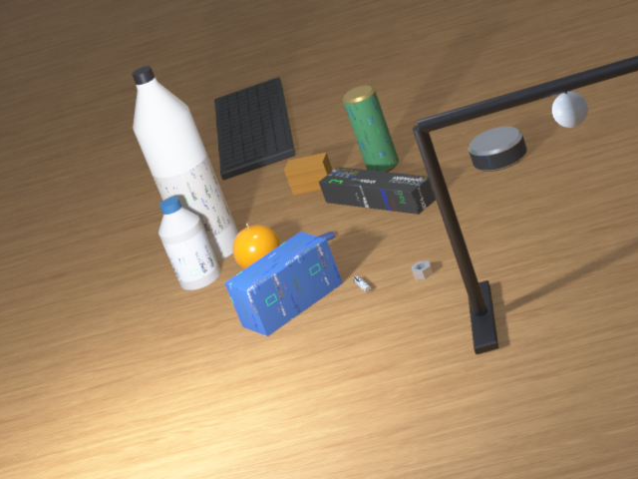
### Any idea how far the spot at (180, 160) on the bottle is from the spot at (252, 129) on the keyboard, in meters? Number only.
0.47

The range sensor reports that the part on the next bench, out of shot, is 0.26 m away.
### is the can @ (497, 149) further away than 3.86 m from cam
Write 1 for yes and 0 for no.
0

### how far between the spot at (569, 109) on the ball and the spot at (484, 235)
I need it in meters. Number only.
0.39

